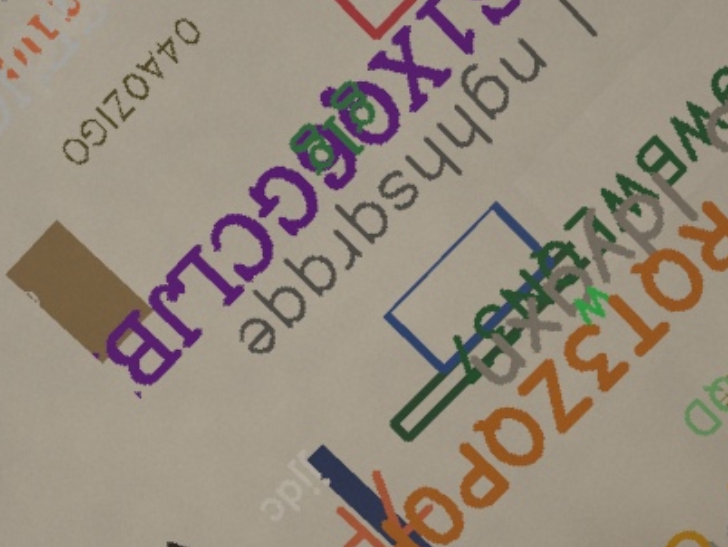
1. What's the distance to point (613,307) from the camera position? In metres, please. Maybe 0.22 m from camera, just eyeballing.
0.166 meters.
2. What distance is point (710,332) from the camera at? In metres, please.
0.168 meters.
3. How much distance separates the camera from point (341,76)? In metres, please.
0.161 meters.
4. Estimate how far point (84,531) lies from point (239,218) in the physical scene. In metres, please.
0.071 meters.
